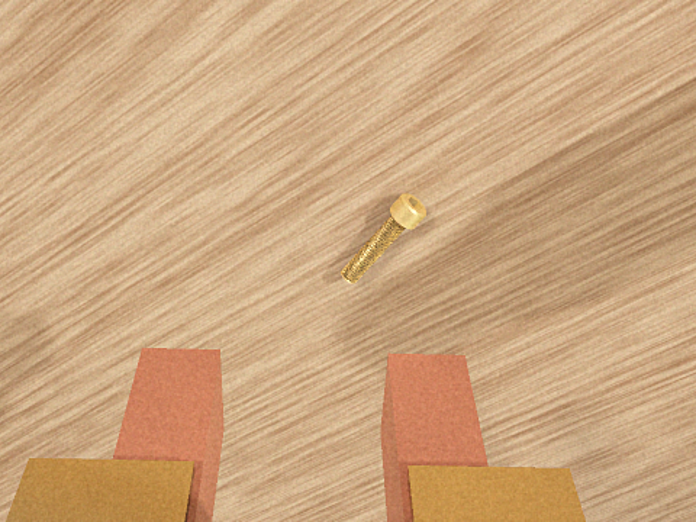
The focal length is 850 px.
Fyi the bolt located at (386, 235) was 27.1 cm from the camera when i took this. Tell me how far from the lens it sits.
You said it's 27.1 cm.

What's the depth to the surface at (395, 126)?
25.8 cm from the camera.

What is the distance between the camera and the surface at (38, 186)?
The camera is 27.3 cm from the surface at (38, 186).

